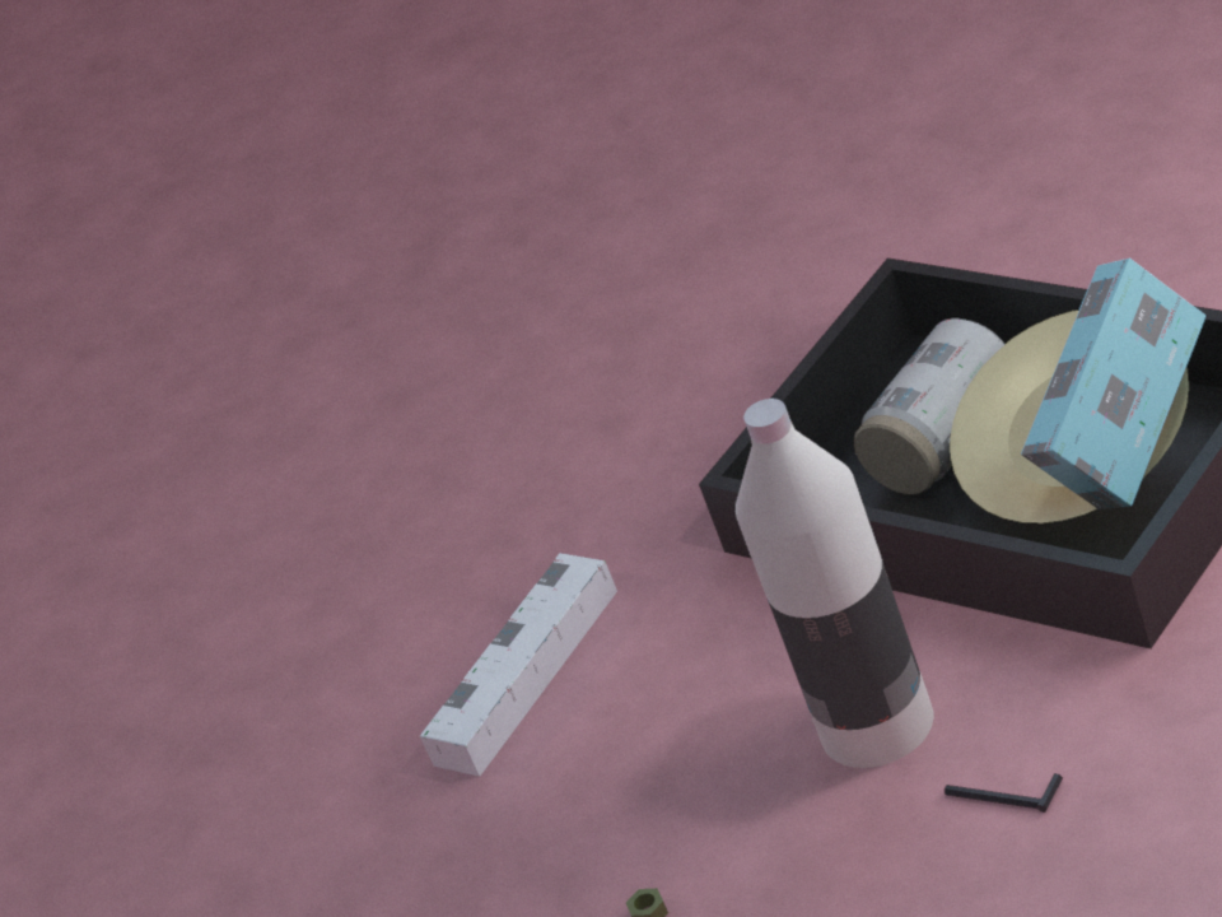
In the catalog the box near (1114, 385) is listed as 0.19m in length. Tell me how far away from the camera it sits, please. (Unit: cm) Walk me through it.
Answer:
Actual size ≈ 19.0 cm, as given
Opposite edges: (1071, 490), (1156, 278)
Size in pixels = √((1156 − 1071)² + (490 − 278)²) = 228 px
Focal length ≈ 3330 px
Distance from the camera = focal length × actual size ÷ size in pixels = 3330 × 19.0 ÷ 228 = 277.5 cm
